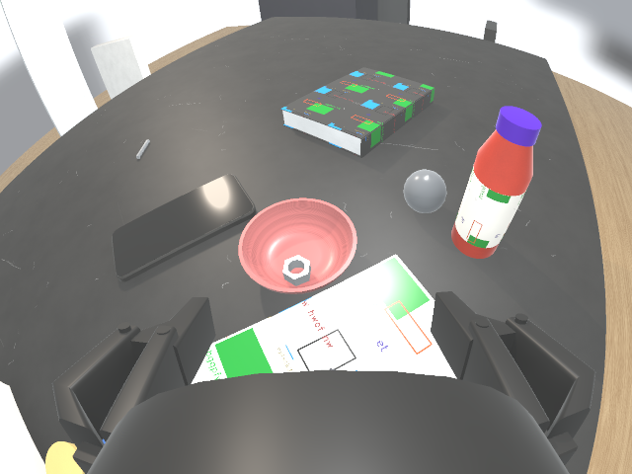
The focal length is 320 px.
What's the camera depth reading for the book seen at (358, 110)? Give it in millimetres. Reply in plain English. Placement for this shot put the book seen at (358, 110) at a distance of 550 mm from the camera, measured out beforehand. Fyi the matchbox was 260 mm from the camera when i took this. It's 550 mm.
